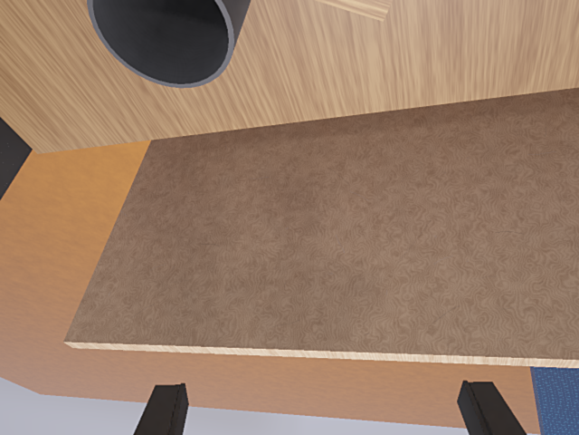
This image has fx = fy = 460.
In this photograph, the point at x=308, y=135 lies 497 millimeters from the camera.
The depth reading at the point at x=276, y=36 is 273 millimeters.
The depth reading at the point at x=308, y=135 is 497 millimeters.
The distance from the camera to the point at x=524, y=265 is 344 millimeters.
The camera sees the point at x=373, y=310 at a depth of 357 millimeters.
